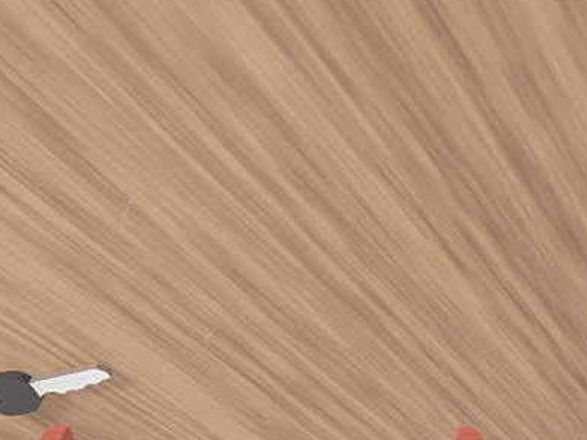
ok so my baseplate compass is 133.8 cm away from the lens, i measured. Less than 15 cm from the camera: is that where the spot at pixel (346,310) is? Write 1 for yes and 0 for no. 0
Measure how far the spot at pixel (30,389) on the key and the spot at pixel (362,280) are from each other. approximately 12.6 cm
